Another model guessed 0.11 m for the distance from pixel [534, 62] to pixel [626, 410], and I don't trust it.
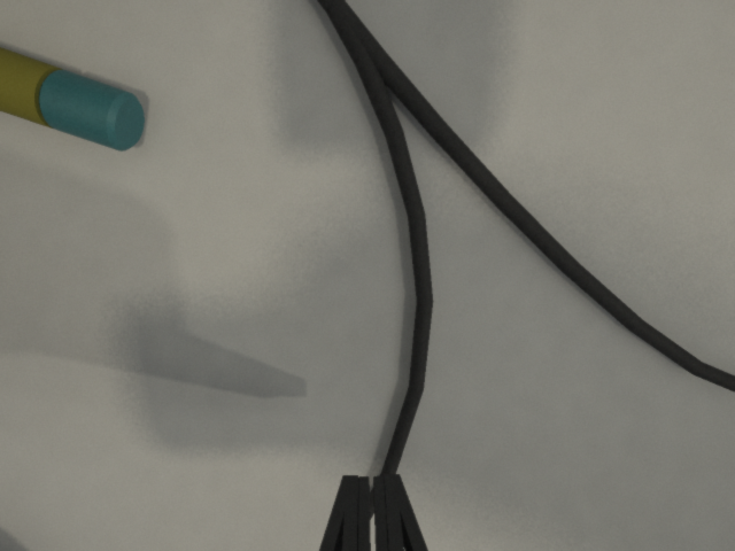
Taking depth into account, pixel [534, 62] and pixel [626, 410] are 0.1 m apart.
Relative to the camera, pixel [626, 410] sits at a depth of 0.11 m.
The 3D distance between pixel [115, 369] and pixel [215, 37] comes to 0.09 m.
